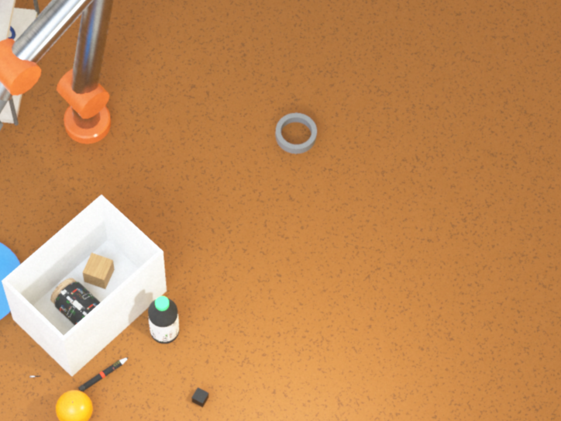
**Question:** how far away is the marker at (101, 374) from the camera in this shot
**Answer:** ~3.99 m

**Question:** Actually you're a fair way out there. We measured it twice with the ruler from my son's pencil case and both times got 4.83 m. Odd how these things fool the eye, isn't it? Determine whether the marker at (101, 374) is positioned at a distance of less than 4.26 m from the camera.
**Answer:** no

